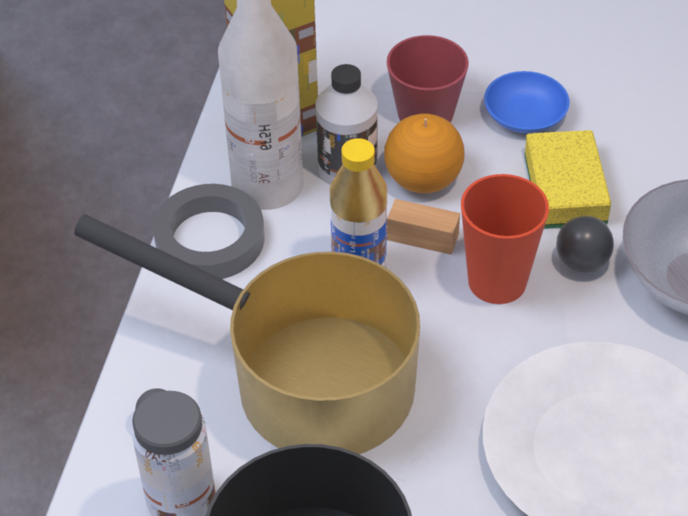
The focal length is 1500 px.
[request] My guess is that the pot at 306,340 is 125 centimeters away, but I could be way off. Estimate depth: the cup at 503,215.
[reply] 147 centimeters
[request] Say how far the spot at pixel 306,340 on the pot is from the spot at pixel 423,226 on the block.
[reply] 17 centimeters
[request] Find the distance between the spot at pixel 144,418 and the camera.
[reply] 124 centimeters
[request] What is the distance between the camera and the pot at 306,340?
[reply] 144 centimeters
